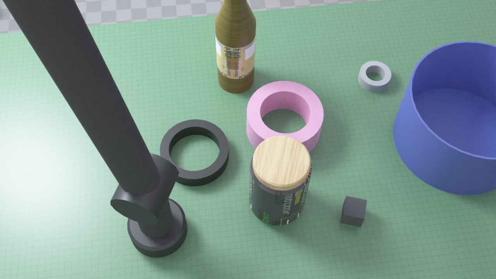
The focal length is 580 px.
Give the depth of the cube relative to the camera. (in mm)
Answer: Estimated at 802 mm.
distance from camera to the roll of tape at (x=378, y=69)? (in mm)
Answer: The roll of tape at (x=378, y=69) sits about 954 mm away.
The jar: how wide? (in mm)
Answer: Roughly 77 mm.
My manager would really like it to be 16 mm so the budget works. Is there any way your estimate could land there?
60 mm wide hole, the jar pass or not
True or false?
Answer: false
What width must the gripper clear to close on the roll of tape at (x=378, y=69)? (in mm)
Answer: I'd say 50 mm.
